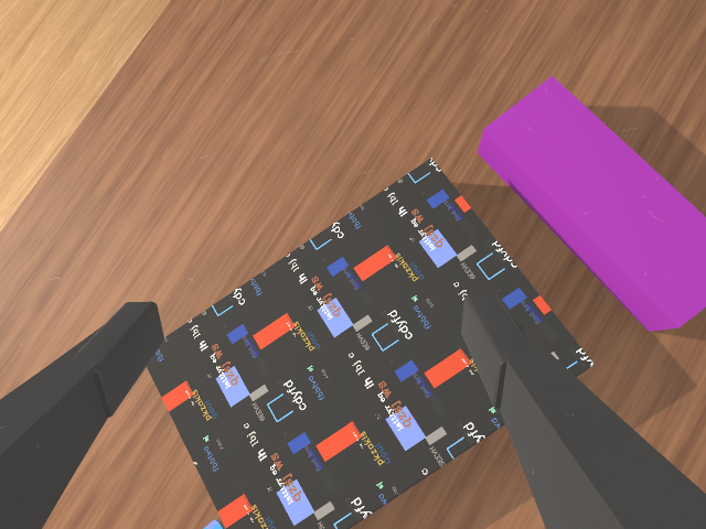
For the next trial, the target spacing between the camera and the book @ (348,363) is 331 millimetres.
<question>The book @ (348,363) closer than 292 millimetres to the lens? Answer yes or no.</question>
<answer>Yes.</answer>
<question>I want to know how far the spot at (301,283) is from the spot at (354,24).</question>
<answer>~197 millimetres.</answer>
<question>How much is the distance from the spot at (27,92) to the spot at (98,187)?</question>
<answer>~1262 millimetres.</answer>
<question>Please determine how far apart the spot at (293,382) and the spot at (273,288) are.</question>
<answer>~55 millimetres.</answer>
